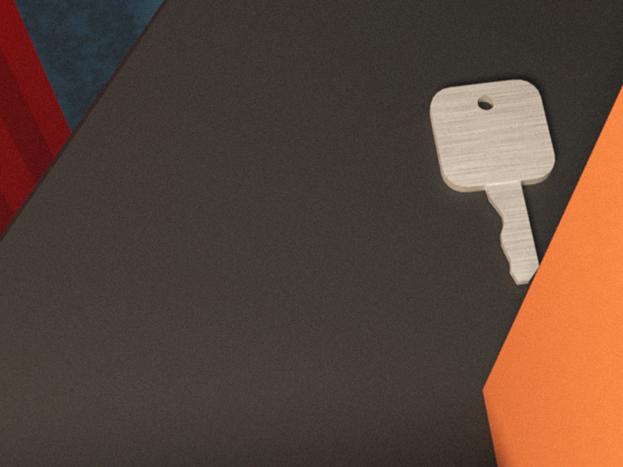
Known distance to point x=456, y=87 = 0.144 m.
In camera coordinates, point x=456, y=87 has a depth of 0.144 m.
